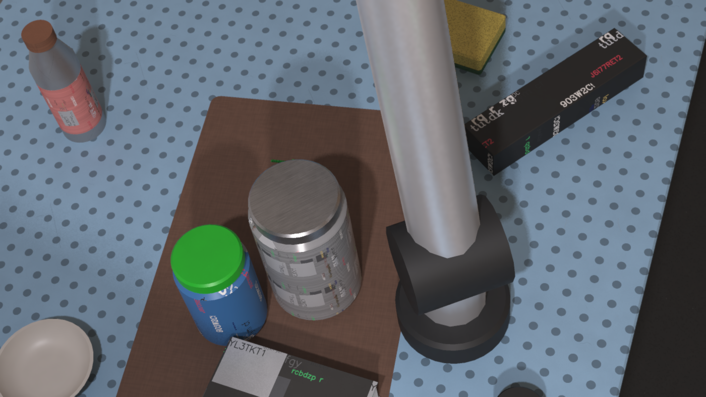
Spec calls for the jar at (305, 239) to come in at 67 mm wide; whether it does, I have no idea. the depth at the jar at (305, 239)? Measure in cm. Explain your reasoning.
Physical size ≈ 8.1 cm
Edges: (258, 251), (352, 228)
Size in the image = √((352 − 258)² + (251 − 228)²) = 97 px
Focal length ≈ 1120 px
Distance = focal length × physical size ÷ size in the image = 1120 × 8.1 ÷ 97 = 93.5 cm
